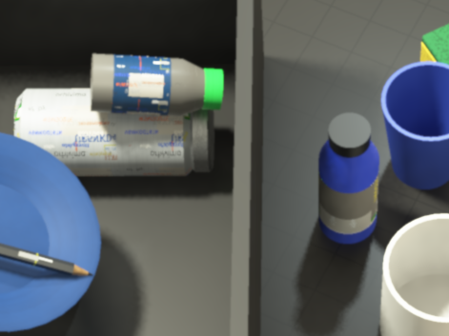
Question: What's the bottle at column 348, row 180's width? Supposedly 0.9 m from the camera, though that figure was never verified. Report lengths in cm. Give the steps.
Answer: Distance from the camera ≈ 128.4 cm
Edge pixels: (318, 177), (377, 177)
Size in the image = 377 − 318 = 59 px
Focal length ≈ 1770 px
Real size = distance from the camera × size in the image ÷ focal length = 128.4 × 59 ÷ 1770 = 4.3 cm
